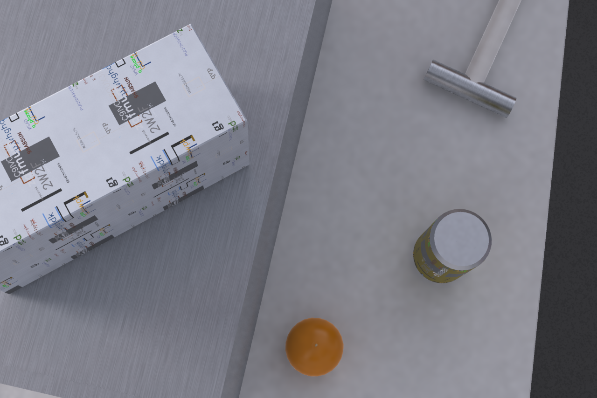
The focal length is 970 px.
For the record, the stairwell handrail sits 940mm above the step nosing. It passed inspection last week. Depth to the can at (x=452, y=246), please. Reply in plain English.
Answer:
Its depth is about 1019mm.
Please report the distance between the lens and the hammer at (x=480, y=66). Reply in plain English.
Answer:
It's 1163mm away.
